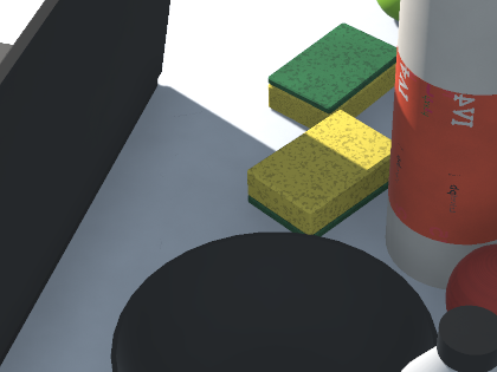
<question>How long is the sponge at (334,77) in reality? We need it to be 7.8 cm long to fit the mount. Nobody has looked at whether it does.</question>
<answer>Somewhere around 9.3 cm.</answer>
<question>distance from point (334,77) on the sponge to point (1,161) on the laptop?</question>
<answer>Close to 34.3 cm.</answer>
